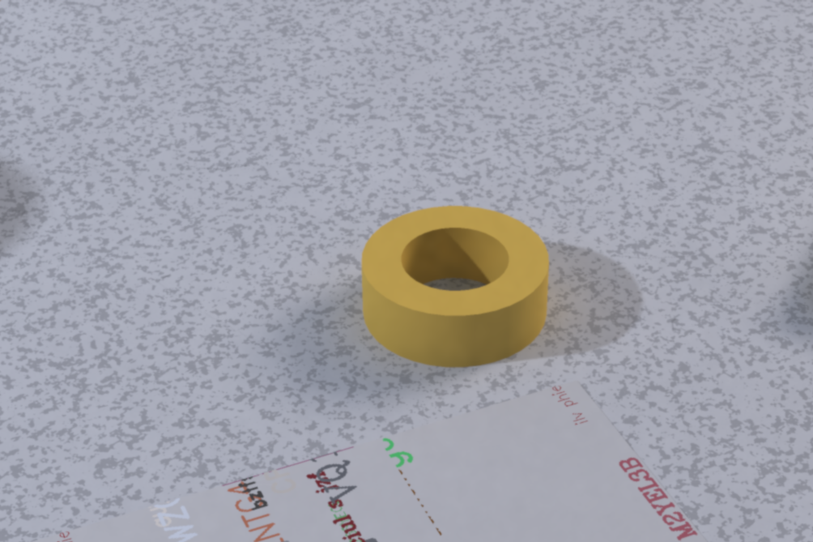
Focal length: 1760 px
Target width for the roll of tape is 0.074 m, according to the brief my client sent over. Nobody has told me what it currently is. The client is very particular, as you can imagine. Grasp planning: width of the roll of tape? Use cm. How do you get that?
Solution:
Distance from the camera ≈ 51.4 cm
Edge pixels: (362, 286), (547, 286)
Size in pixels = 547 − 362 = 185 px
Real size = distance from the camera × size in pixels / focal length = 51.4 × 185 / 1760 = 5.4 cm
